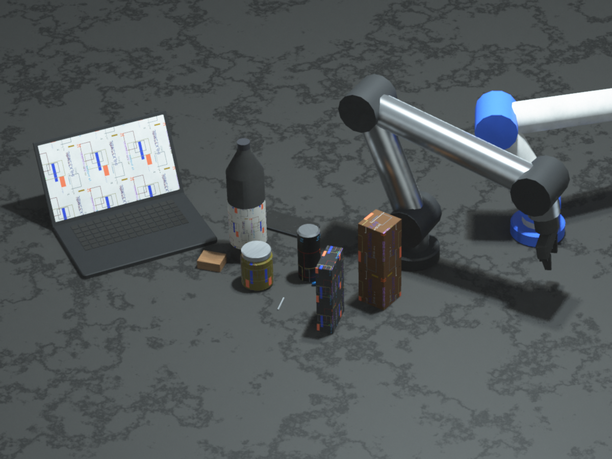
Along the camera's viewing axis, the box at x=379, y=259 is 424 centimeters out.
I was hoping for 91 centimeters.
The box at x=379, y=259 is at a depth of 424 centimeters.
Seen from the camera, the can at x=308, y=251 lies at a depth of 436 centimeters.
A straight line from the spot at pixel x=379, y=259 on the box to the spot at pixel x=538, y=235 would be 46 centimeters long.
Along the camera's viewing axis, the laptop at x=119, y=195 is 466 centimeters out.
